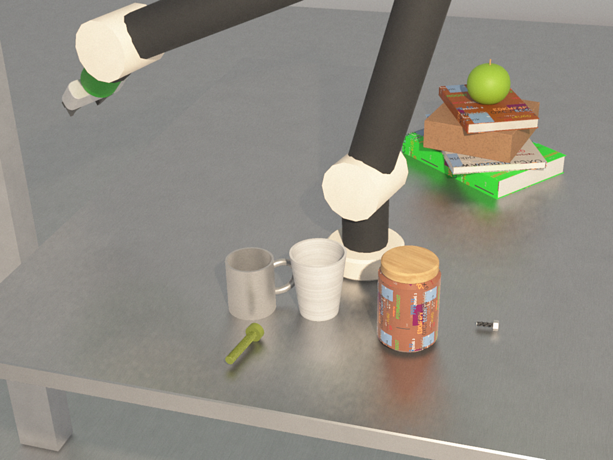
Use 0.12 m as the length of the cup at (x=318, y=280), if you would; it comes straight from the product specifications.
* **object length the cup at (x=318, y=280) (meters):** 0.12
